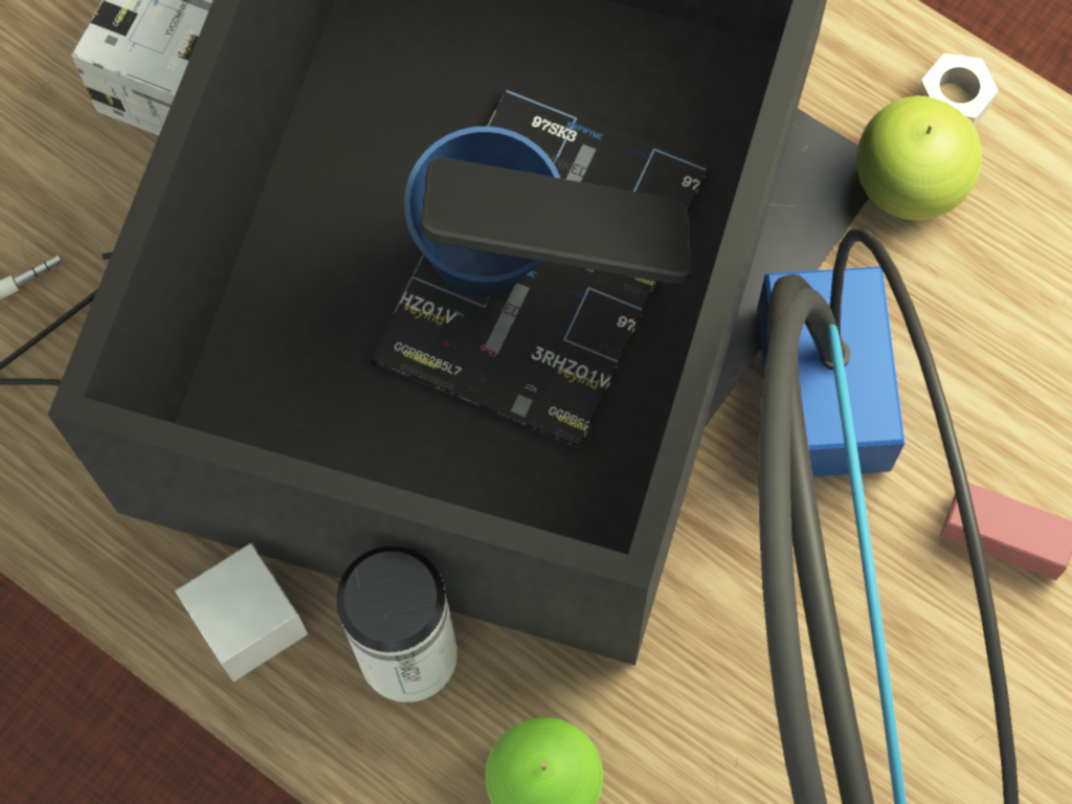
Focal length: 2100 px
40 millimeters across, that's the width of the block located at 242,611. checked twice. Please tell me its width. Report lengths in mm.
40 millimeters
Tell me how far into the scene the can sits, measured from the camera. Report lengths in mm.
878 millimeters
